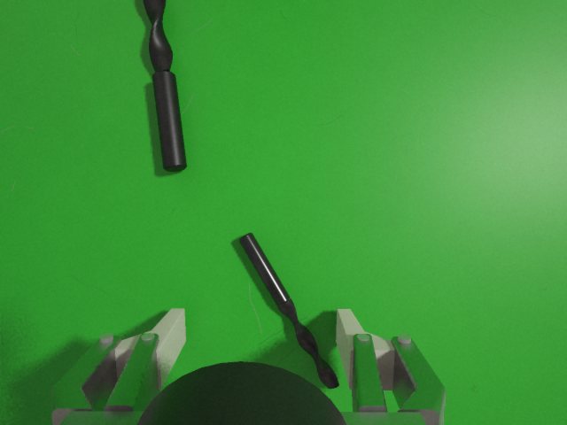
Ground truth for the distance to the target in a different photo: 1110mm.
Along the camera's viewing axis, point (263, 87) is 181mm out.
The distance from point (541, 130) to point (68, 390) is 216mm.
